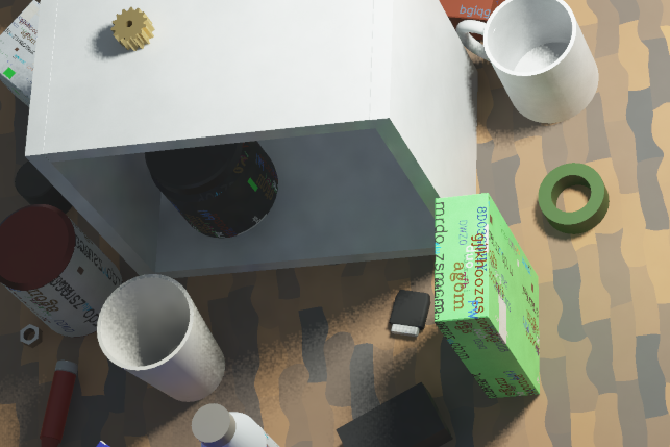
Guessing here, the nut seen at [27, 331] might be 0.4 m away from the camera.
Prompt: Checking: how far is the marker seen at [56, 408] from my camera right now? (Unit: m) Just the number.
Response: 1.99

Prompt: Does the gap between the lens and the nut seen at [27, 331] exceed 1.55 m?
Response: yep

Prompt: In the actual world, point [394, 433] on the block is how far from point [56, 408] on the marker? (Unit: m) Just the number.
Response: 0.29

